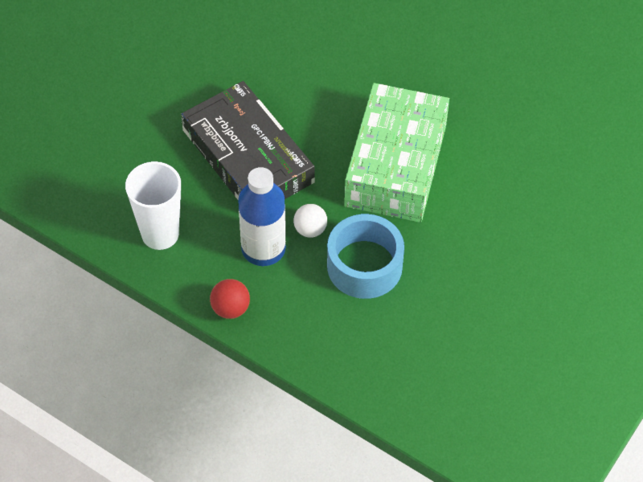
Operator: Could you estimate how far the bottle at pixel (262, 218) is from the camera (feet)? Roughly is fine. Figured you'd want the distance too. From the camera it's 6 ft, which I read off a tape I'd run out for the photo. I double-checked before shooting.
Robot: 6 ft
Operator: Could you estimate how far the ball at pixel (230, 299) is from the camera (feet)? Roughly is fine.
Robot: approx. 6 ft
